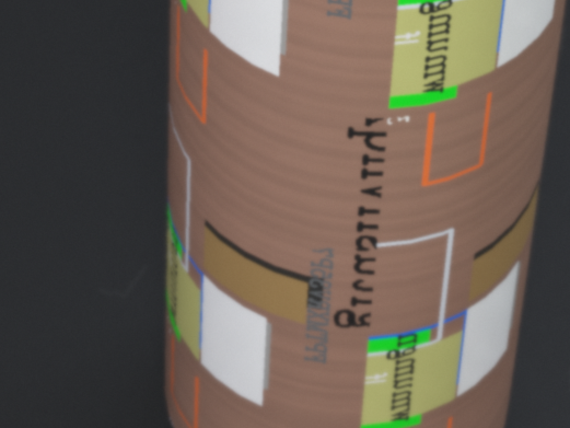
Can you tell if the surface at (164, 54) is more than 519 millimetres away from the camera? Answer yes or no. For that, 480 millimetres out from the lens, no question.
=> No.
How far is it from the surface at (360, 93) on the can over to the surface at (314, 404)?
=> 56 millimetres.
